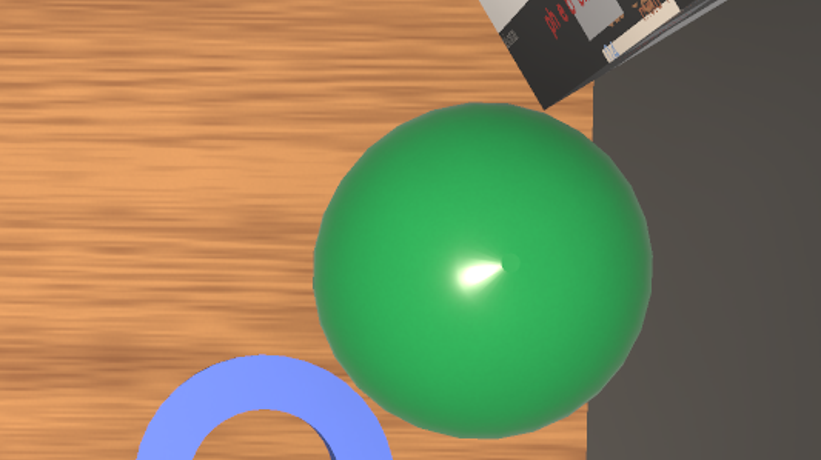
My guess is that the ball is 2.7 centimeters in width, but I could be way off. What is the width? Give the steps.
Depth ≈ 32.5 cm
Edges: (334, 193), (630, 348)
Size in the image = √((630 - 334)² + (348 - 193)²) = 334 px
Focal length ≈ 1700 px
Real size = depth · size in the image / focal length = 32.5 · 334 / 1700 = 6.4 cm
